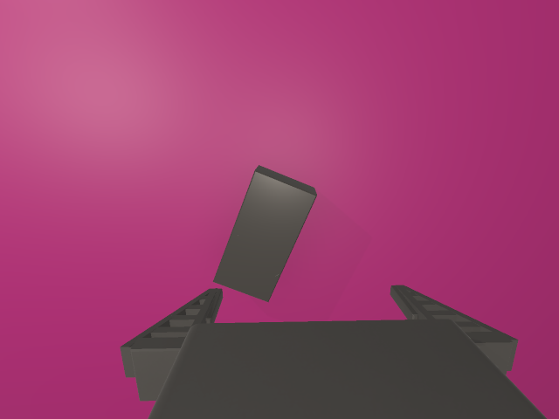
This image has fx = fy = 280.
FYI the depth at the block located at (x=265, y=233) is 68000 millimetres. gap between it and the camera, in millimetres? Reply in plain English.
It looks closer to 216 millimetres, so I'd double-check that 68000 millimetres.
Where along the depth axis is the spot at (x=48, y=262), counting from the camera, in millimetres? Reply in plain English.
Its depth is about 263 millimetres.
